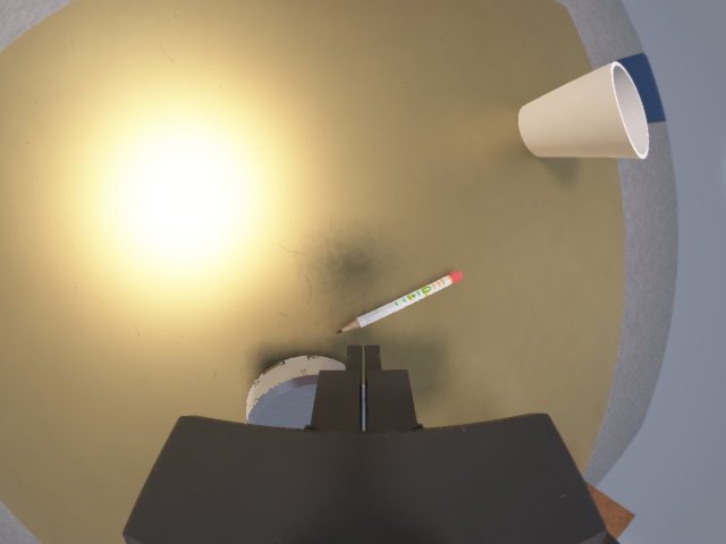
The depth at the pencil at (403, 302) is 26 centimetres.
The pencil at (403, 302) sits 26 centimetres from the camera.
